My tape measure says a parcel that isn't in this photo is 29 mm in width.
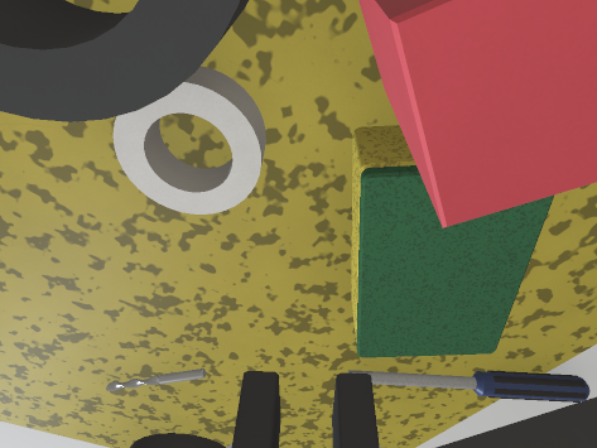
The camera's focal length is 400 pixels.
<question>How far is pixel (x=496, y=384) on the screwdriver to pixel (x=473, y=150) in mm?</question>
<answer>About 229 mm</answer>
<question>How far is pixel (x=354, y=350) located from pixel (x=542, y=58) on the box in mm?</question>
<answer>About 214 mm</answer>
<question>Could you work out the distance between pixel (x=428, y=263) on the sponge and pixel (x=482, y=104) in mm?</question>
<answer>About 93 mm</answer>
